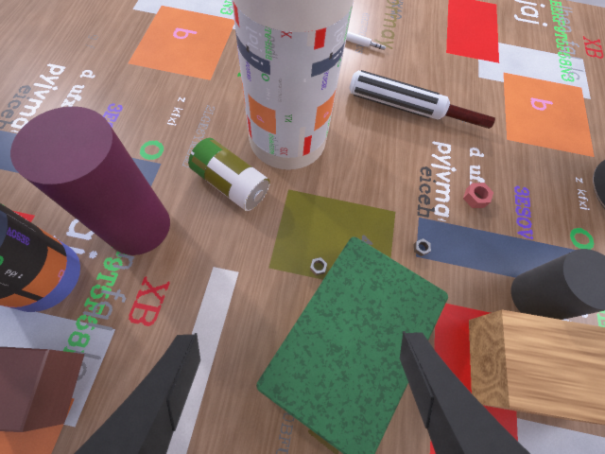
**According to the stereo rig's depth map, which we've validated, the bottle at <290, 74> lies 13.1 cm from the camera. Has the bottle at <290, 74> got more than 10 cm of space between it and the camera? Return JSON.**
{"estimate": true}

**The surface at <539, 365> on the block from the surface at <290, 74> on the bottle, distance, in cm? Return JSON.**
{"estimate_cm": 14.5}

